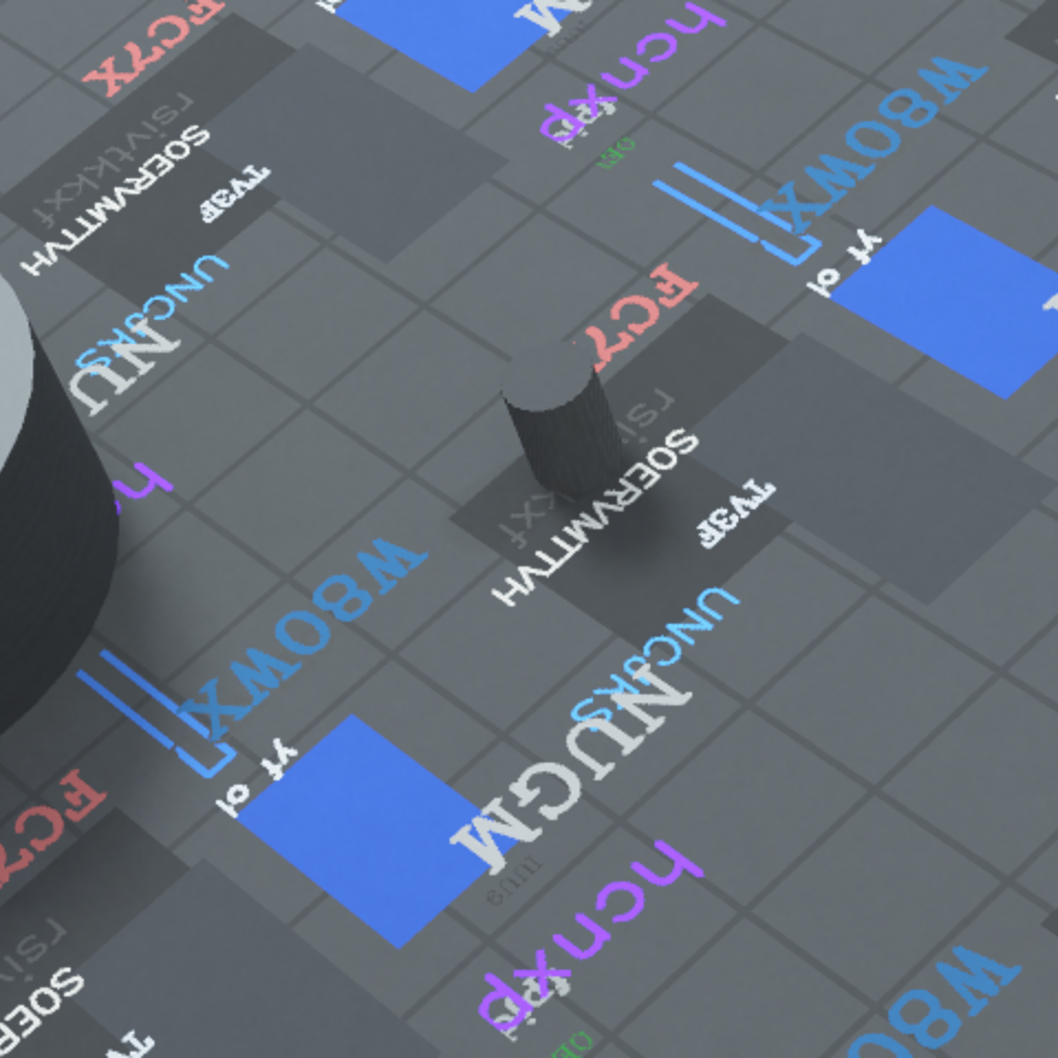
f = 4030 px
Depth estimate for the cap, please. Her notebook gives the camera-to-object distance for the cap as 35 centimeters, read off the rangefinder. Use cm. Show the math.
Depth ≈ 35.0 cm (from the question)
So the depth is 35.0 cm.
